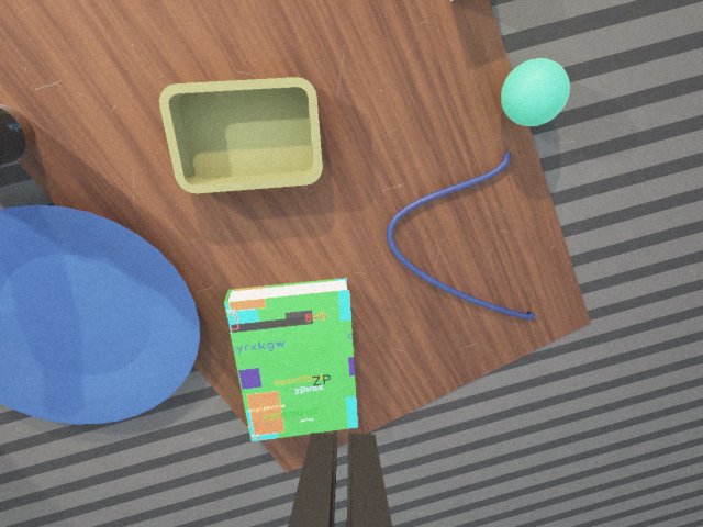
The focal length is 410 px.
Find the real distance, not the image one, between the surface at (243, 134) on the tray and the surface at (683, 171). 463 mm
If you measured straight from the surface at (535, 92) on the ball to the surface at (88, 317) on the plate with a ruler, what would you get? 471 mm
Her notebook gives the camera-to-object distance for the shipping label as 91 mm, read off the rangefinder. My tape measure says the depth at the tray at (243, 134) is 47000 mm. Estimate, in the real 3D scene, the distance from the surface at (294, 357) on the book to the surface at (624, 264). 394 mm
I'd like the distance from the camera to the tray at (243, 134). 47000 mm can't be right. It looks like about 374 mm.
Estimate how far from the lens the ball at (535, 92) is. 343 mm
